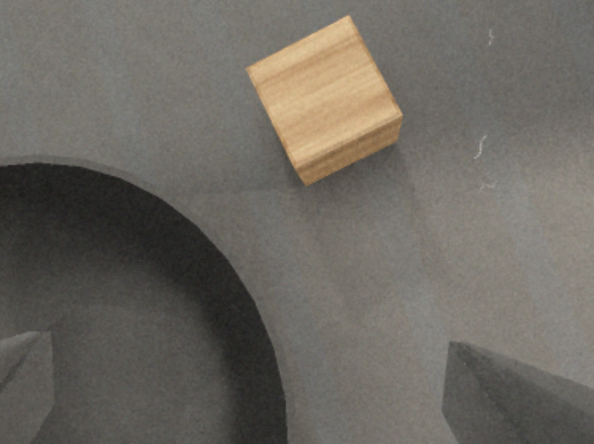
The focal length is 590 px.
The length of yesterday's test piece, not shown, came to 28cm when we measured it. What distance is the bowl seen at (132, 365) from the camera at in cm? 26.2
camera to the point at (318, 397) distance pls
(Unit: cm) 25.5
